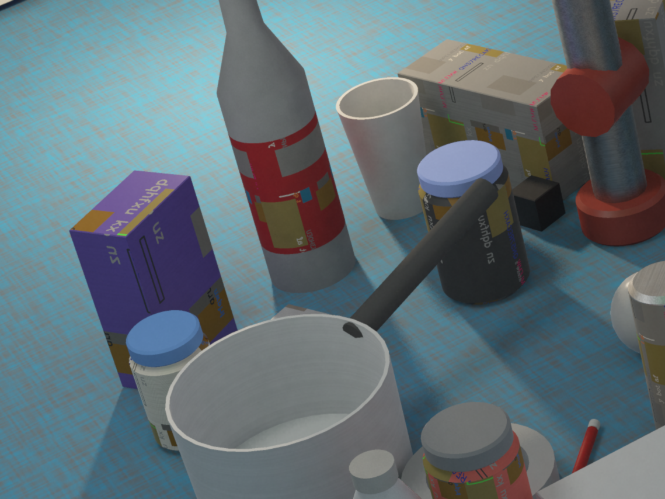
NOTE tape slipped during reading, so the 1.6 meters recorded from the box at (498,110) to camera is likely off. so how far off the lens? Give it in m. Depth: 1.97 meters.
